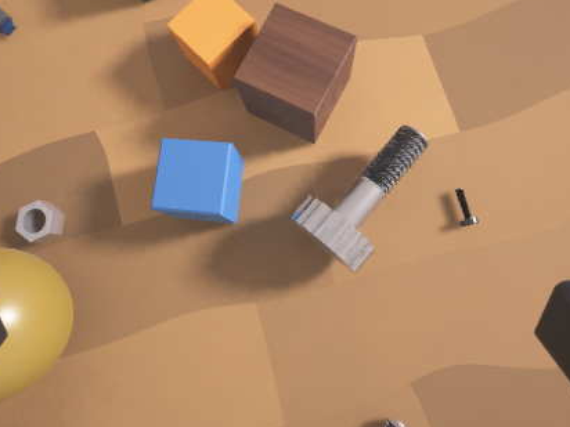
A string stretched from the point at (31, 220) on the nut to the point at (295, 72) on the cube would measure 6.3 inches.
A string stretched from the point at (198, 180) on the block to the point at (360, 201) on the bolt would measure 2.8 inches.
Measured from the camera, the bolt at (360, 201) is 6.9 inches away.
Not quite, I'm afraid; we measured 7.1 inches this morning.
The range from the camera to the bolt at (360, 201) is 7.1 inches.
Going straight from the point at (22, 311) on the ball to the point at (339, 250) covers 5.2 inches.
